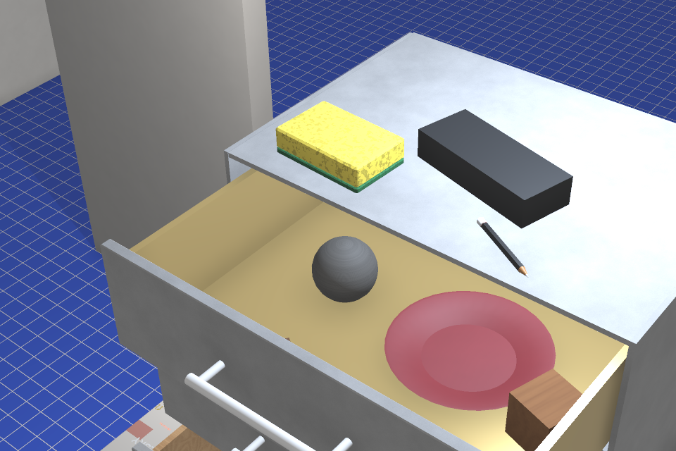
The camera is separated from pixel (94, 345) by 281.1 centimeters.
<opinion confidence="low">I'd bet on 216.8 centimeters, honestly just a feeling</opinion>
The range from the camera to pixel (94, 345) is 281.1 centimeters.
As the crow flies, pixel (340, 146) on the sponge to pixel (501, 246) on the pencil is 19.1 centimeters.
